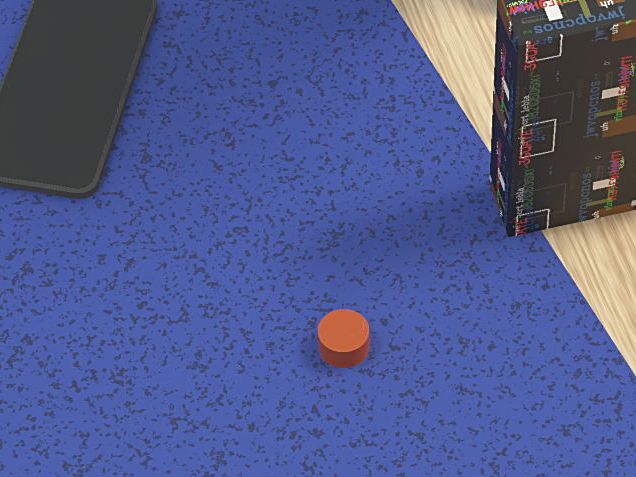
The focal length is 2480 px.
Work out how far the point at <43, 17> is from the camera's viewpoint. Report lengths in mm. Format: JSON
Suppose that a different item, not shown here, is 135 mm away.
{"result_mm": 1368}
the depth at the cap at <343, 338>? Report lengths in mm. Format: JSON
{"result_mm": 1230}
